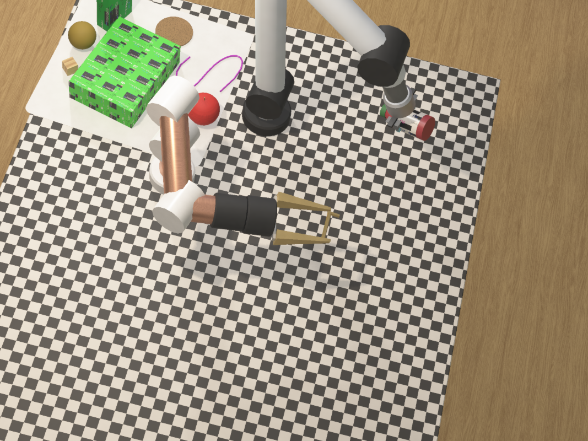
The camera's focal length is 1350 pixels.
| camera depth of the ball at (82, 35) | 3.16 metres |
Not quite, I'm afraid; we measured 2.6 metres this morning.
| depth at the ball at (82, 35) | 2.6 metres |
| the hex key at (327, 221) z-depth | 2.35 metres |
